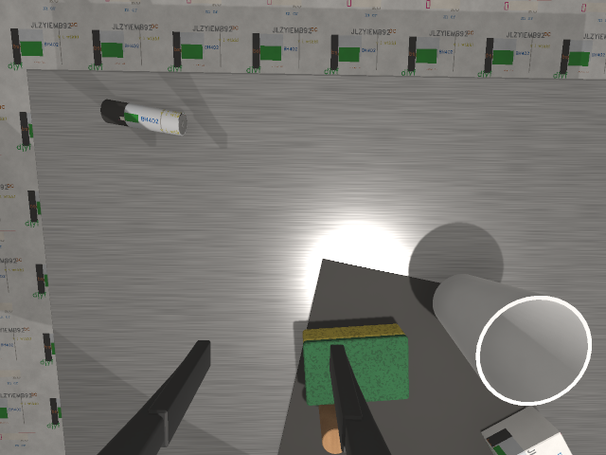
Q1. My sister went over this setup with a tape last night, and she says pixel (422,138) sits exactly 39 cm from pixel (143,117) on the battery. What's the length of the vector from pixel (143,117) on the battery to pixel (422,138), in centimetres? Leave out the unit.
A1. 39

